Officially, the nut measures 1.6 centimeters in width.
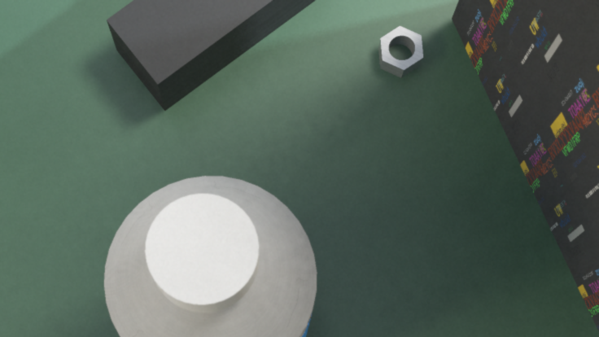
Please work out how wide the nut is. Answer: 1.6 centimeters.
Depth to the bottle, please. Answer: 24.6 centimeters.
